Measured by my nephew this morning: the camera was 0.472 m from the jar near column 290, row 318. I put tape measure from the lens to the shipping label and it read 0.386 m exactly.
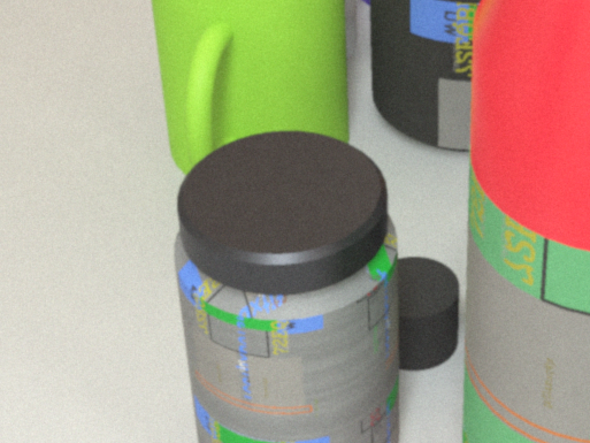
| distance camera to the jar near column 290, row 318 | 0.472 m |
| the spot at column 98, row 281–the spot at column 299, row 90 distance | 0.112 m |
